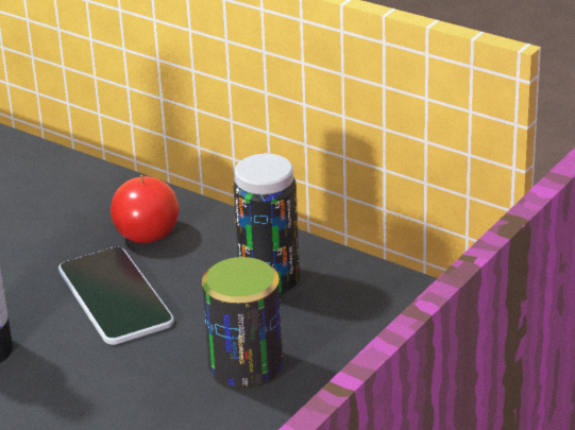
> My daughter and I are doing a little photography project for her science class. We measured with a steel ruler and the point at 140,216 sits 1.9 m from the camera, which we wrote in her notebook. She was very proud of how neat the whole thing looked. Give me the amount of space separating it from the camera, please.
1.9 m
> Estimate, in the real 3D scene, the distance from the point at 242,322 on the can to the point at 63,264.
0.32 m
